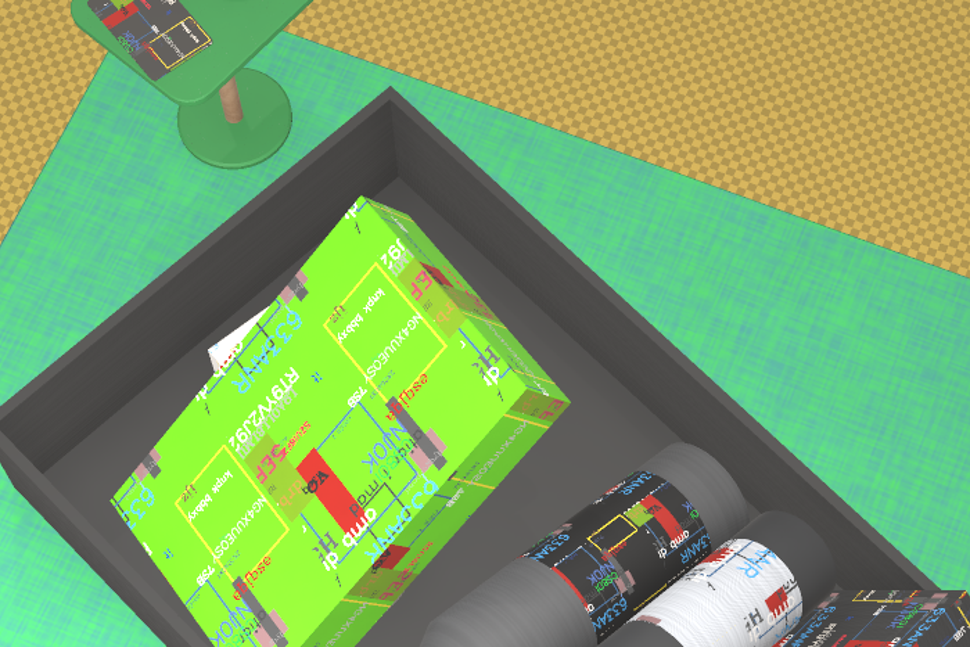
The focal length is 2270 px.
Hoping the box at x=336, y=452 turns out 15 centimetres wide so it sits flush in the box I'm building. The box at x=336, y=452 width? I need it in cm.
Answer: 20 cm
